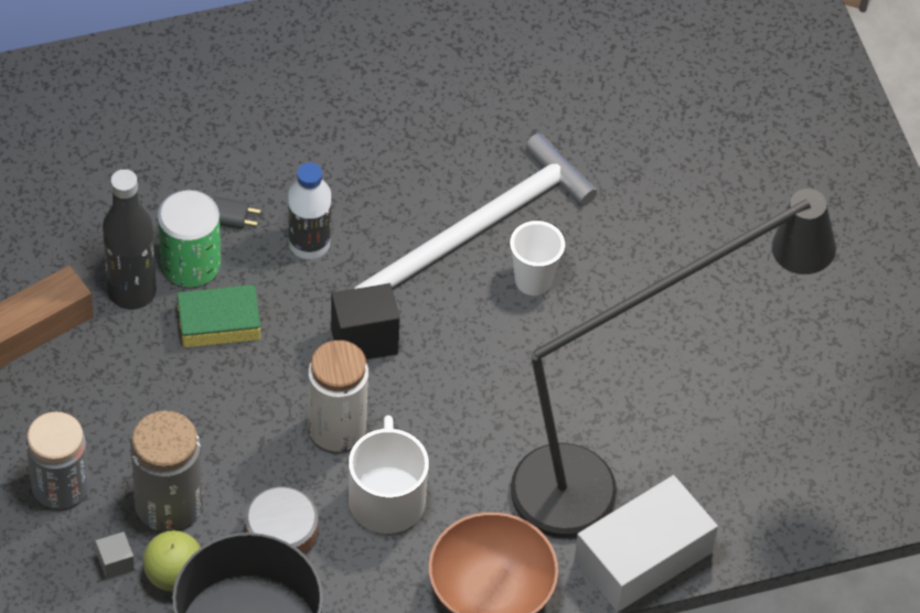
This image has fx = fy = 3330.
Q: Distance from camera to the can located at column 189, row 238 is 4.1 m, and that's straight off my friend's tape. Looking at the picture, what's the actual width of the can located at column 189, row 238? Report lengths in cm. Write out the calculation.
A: Depth = 410.0 cm (given)
Opposite edges: (158, 239), (218, 237)
Apparent size = √((218 - 158)² + (239 - 237)²) = 60 px
Physical size = depth × apparent size / focal length = 410.0 × 60 / 3330 = 7.4 cm
